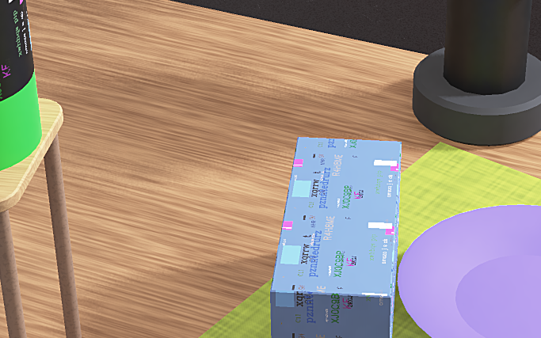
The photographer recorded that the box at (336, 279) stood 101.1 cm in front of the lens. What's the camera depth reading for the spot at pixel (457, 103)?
133.7 cm.
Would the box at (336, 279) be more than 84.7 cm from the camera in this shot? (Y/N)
Y.
